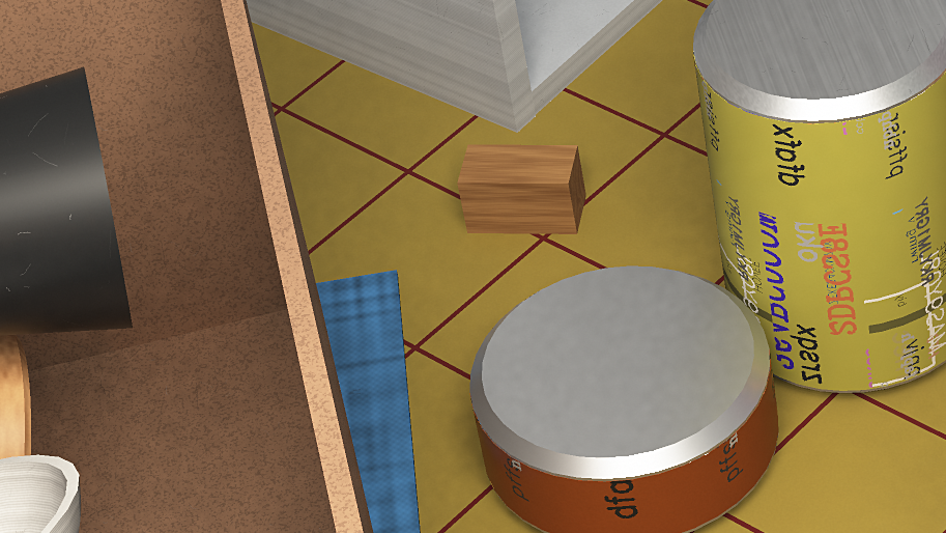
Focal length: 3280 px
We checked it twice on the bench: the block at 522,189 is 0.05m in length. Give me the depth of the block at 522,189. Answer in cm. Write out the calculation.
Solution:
Real span ≈ 5.0 cm (your figure)
Edge pixels: (459, 189), (584, 189)
Apparent span = 584 − 459 = 125 px
Depth = focal length × real span ÷ apparent span = 3280 × 5.0 ÷ 125 = 131.2 cm
